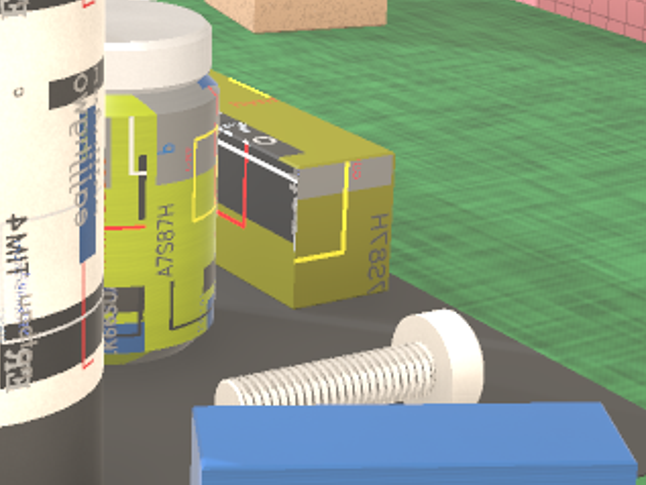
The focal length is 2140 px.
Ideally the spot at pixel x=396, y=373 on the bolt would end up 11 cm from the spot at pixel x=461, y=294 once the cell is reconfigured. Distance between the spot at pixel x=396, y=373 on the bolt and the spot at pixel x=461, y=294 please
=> 11.9 cm.
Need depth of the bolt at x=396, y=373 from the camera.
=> 58.5 cm.
